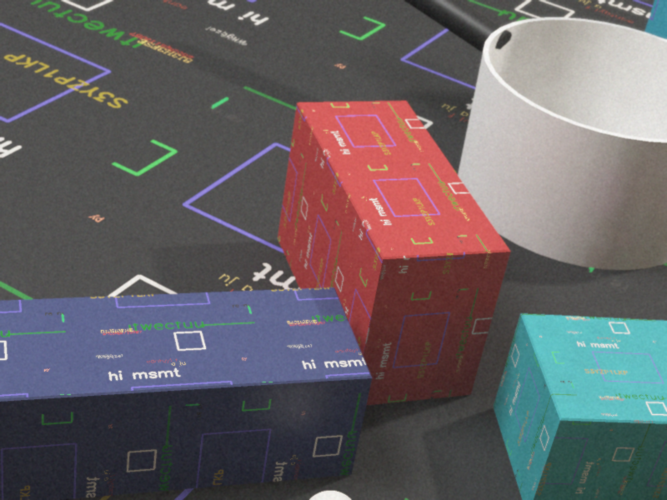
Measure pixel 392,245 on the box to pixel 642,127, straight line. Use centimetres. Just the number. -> 35.8
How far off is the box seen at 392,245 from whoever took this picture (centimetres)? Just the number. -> 57.8
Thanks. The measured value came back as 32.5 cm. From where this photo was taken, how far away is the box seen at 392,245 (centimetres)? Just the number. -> 32.5
